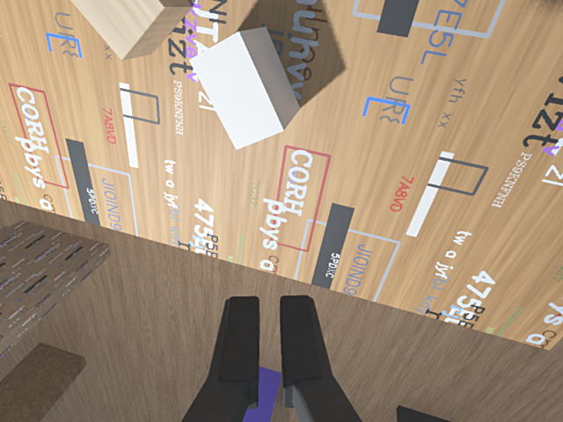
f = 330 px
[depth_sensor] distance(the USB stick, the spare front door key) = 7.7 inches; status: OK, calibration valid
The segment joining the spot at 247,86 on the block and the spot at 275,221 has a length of 5.4 inches.
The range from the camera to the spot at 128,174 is 12.2 inches.
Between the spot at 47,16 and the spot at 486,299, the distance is 16.7 inches.
